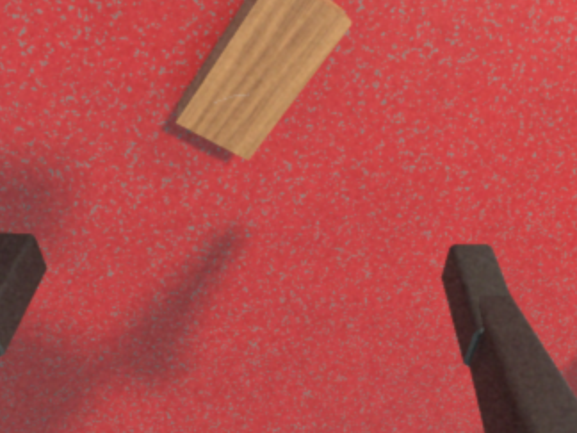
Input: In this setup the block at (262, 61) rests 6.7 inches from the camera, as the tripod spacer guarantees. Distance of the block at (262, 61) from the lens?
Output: 6.7 inches
